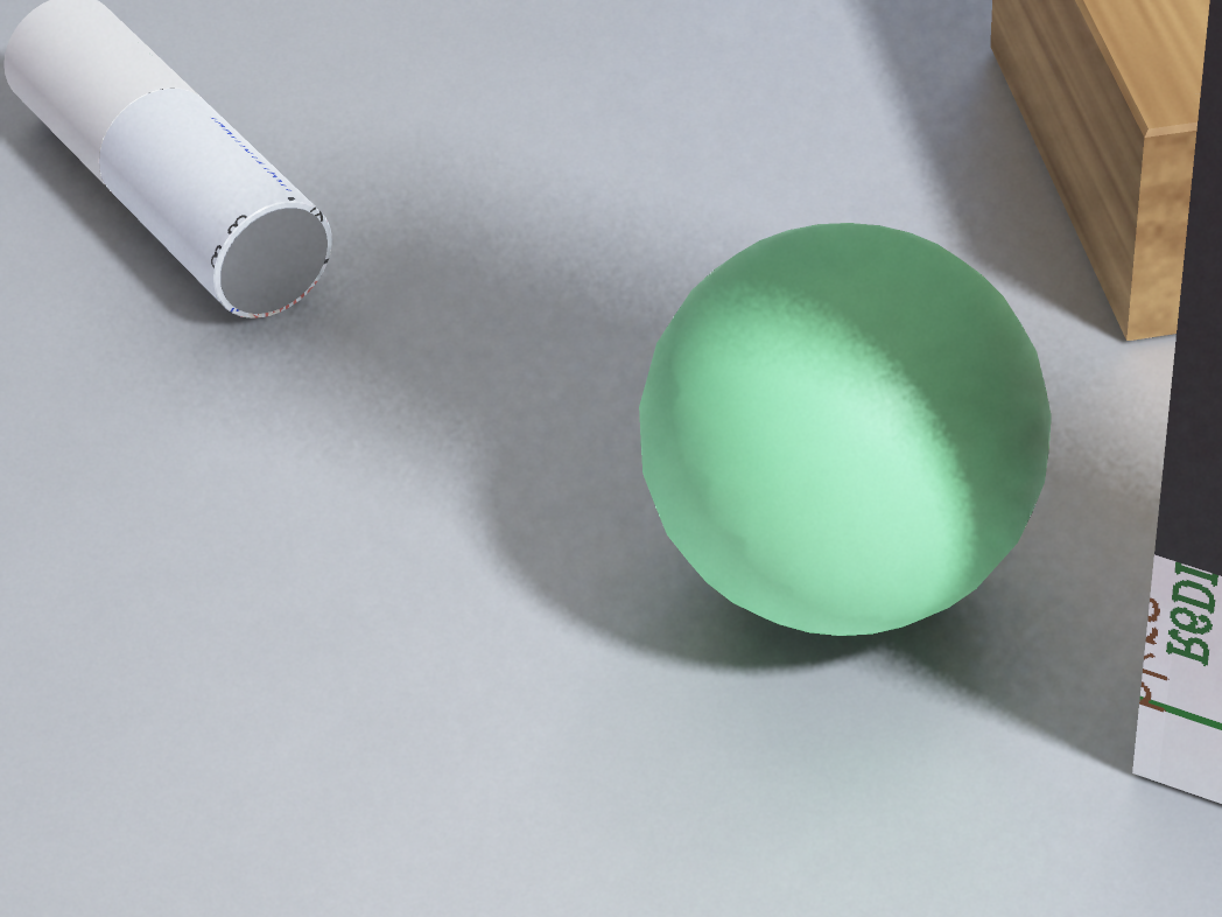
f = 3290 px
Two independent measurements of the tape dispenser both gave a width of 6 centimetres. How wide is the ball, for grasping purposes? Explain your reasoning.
Distance ≈ 44.4 cm
Edges: (654, 504), (1035, 351)
Span in the image = √((1035 - 654)² + (504 - 351)²) = 411 px
Actual span = distance × span in the image / focal length = 44.4 × 411 / 3290 = 5.5 cm
